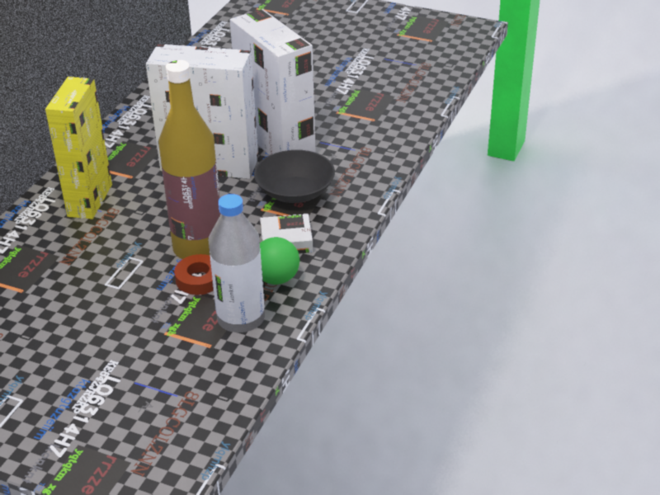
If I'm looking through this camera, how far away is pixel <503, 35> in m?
It's 2.18 m away.

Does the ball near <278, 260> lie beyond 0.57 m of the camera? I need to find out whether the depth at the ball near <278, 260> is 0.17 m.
Yes

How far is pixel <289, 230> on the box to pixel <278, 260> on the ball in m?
That's roughly 0.11 m.

